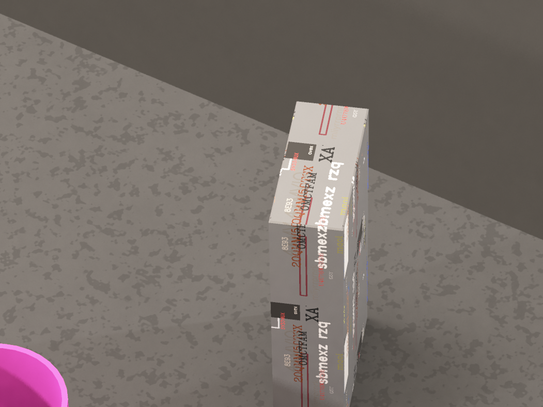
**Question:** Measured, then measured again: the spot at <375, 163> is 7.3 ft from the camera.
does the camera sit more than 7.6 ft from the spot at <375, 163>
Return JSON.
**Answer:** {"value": false}

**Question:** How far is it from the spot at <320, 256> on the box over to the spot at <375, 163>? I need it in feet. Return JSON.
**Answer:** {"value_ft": 2.1}

